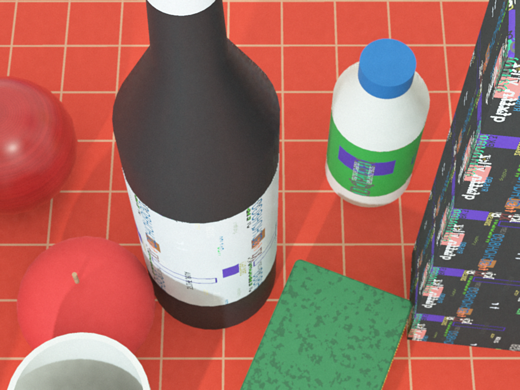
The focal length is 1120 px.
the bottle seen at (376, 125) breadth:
52mm
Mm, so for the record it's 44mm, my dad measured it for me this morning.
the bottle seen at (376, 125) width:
44mm
